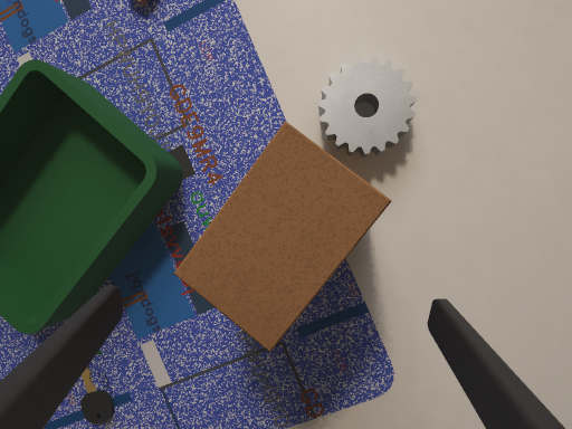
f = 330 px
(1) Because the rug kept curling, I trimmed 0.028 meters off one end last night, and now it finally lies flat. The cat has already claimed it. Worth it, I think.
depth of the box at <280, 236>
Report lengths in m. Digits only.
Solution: 0.131
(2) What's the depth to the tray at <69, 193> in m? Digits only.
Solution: 0.236
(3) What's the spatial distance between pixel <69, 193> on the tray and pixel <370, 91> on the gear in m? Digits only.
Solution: 0.216
